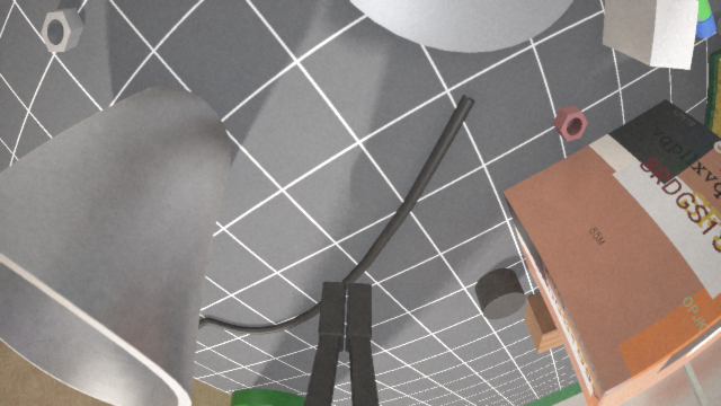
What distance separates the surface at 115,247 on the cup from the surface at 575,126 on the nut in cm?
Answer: 15.9
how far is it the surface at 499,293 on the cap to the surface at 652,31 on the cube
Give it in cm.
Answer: 14.6
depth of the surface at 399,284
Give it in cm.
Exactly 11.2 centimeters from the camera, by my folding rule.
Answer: 11.2
